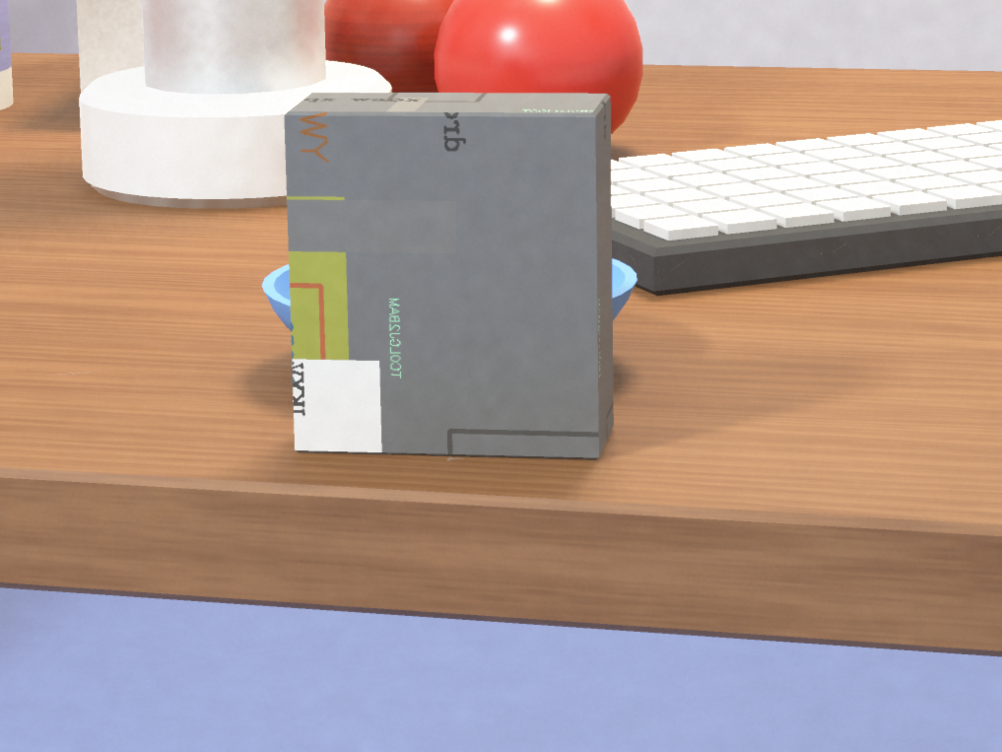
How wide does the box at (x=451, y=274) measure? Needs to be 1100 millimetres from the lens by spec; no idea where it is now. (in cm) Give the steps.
Depth ≈ 77.3 cm
Edges: (289, 278), (611, 274)
Size in the image = √((611 - 289)² + (278 - 274)²) = 322 px
Focal length ≈ 3300 px
Physical size = depth × size in the image / focal length = 77.3 × 322 / 3300 = 7.5 cm
